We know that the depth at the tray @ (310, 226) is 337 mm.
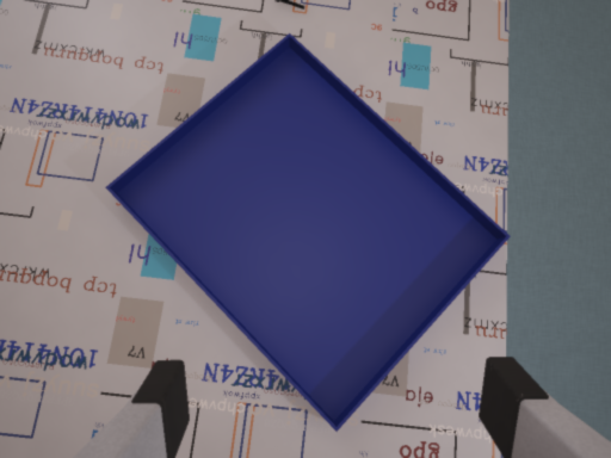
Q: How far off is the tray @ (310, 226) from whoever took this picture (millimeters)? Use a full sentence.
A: Along the camera's viewing axis, the tray @ (310, 226) is 337 mm out.
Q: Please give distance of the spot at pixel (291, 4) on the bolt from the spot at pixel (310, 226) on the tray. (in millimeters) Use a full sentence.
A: The segment joining the spot at pixel (291, 4) on the bolt and the spot at pixel (310, 226) on the tray has a length of 227 mm.
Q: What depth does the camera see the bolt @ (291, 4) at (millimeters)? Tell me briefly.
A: The depth of the bolt @ (291, 4) is 380 mm.
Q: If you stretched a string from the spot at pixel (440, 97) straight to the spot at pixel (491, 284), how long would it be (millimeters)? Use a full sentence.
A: Taking depth into account, the spot at pixel (440, 97) and the spot at pixel (491, 284) are 184 mm apart.
